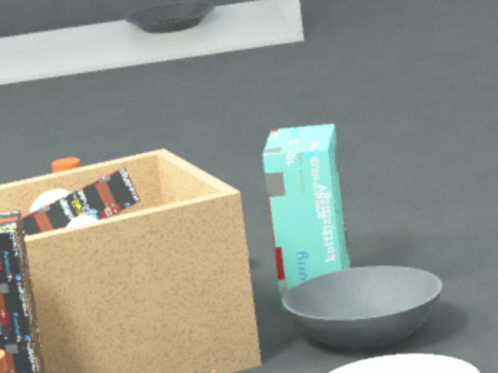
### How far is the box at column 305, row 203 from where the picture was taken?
about 7.5 feet

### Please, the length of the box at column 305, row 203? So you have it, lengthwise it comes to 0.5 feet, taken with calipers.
0.5 feet

